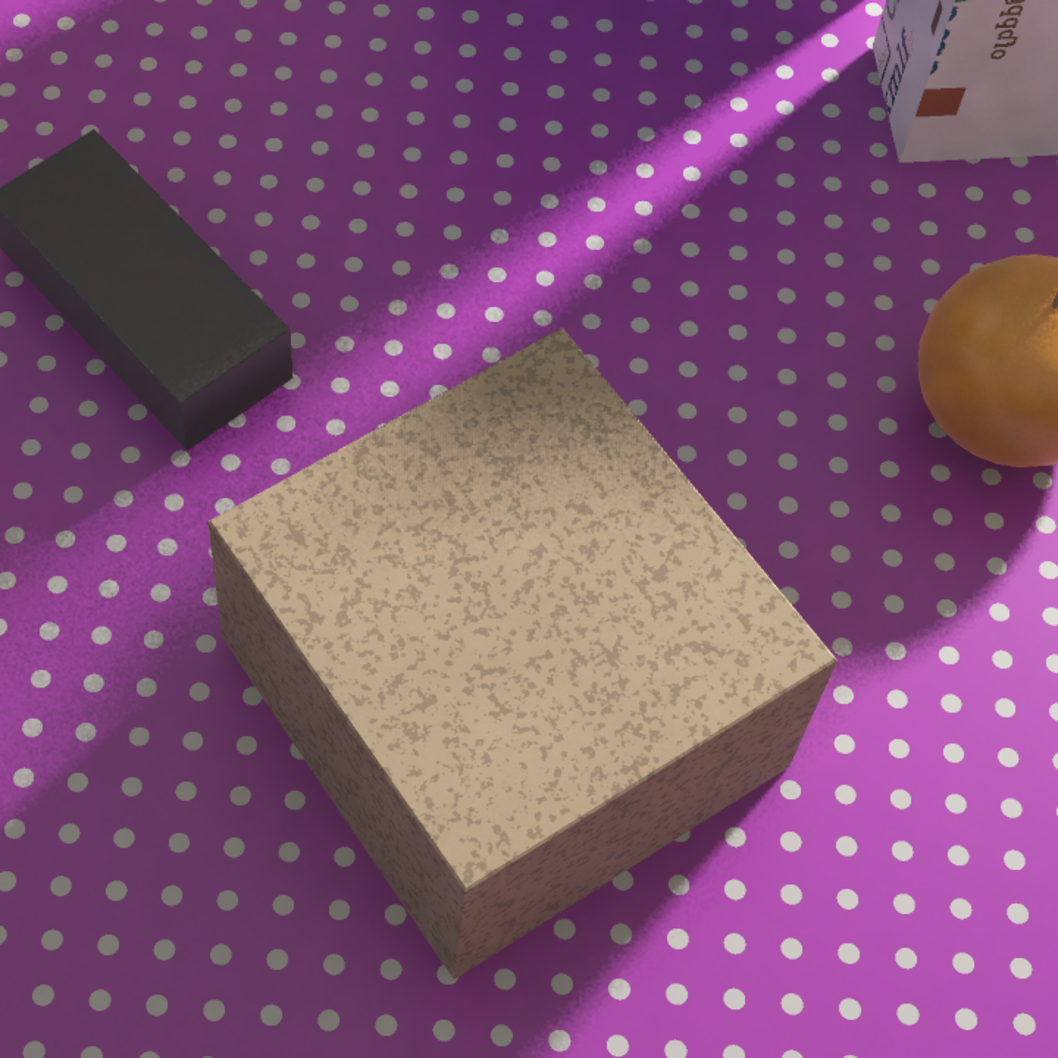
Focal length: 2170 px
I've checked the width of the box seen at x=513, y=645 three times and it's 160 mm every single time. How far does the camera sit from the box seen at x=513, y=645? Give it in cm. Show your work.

Actual size = 16.0 cm, as given
Opposite edges: (312, 770), (707, 502)
Size in pixels = sqrt((707 - 312)^2 + (770 - 502)^2) = 477 px
Depth = focal length * actual size / size in pixels = 2170 * 16.0 / 477 = 72.8 cm
